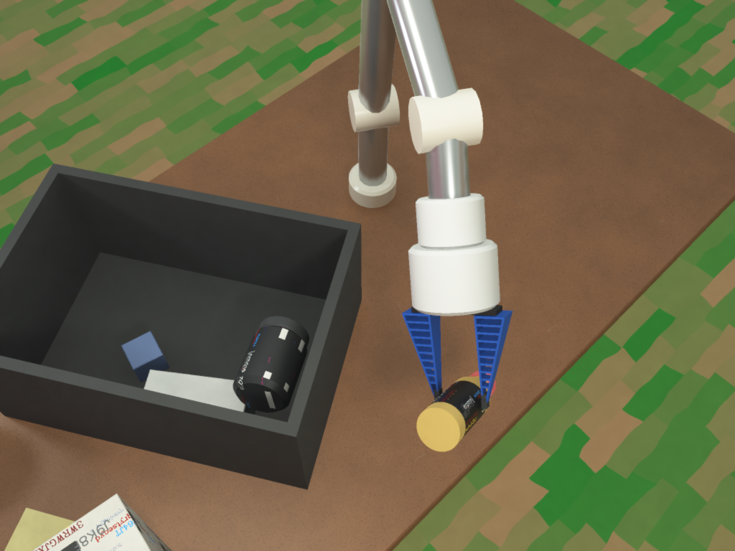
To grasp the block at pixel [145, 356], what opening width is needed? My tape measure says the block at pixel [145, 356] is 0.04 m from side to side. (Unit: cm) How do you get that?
Actual size = 4.0 cm, as given
No estimate is needed, so the answer is 4.0 cm.
